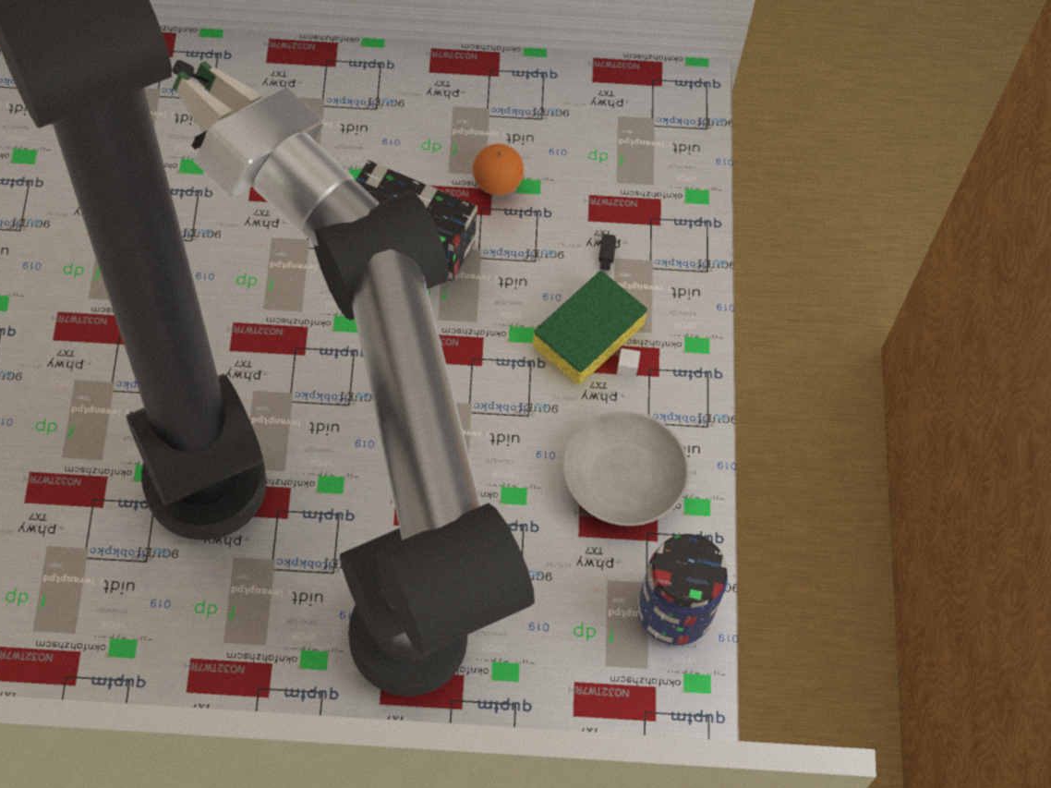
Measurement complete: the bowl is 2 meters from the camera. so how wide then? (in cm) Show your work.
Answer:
Depth ≈ 200.0 cm (given)
Endpoints: (563, 468), (689, 468)
Span in pixels = 689 − 563 = 126 px
Focal length ≈ 1870 px
Actual span = depth × span in pixels / focal length = 200.0 × 126 / 1870 = 13.5 cm
